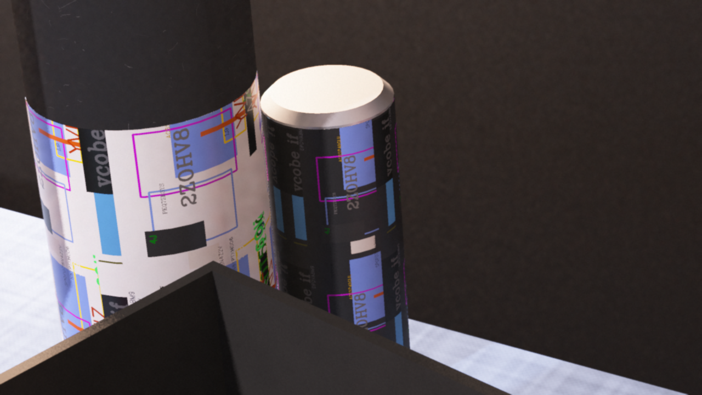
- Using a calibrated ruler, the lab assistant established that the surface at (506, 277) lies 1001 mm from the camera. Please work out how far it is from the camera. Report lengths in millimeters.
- 1001 mm
